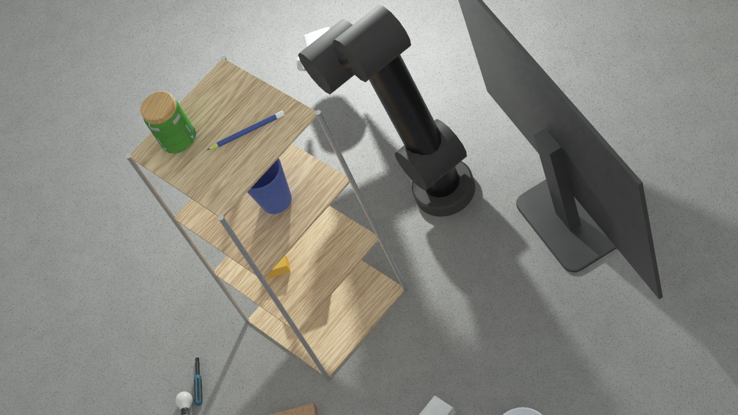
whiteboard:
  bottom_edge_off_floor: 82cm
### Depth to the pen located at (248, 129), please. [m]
Approximately 2.2 meters.

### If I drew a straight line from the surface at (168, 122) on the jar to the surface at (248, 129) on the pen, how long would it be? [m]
Approximately 0.13 meters.

